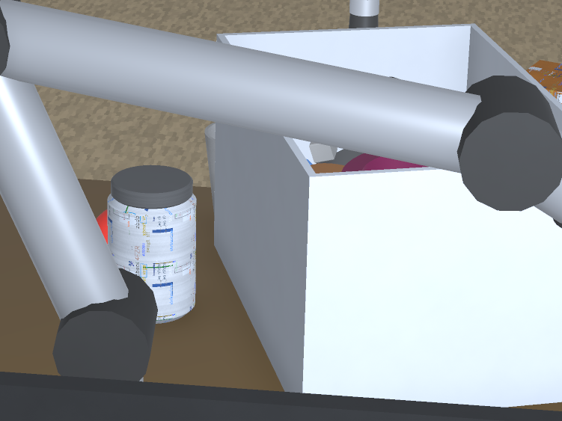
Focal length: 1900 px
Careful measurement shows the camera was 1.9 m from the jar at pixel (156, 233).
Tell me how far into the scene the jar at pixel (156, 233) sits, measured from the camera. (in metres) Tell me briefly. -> The camera is 1.9 m from the jar at pixel (156, 233).
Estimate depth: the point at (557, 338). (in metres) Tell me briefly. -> The camera is 1.78 m from the point at (557, 338).
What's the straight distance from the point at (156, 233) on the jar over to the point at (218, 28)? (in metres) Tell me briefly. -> I get 3.89 m.
